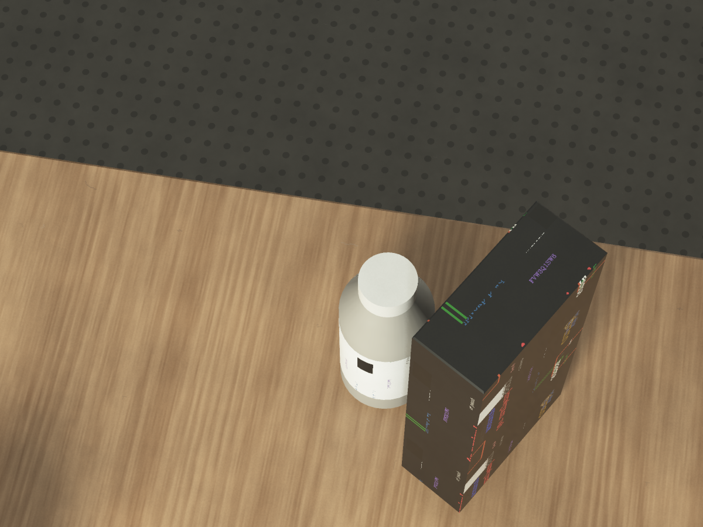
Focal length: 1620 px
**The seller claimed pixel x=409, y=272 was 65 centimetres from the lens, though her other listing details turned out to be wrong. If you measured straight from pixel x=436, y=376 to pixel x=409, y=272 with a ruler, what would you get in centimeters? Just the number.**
8.6

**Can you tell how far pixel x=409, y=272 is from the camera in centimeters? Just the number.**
81.3

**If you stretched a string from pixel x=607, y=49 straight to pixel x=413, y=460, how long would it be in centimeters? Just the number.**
123.2

